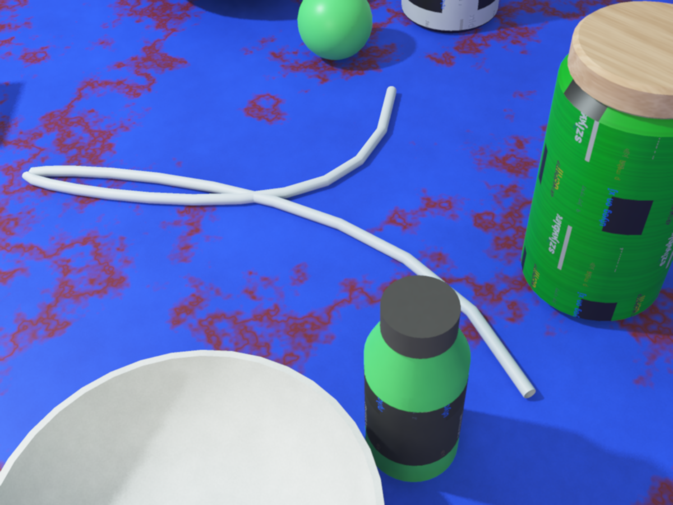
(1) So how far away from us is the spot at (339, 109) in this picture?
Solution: 539 mm
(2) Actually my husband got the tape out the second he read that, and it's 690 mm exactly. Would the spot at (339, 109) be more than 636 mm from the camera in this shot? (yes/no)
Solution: Yes
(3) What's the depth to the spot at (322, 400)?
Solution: 425 mm
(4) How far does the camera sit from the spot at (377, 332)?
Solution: 396 mm
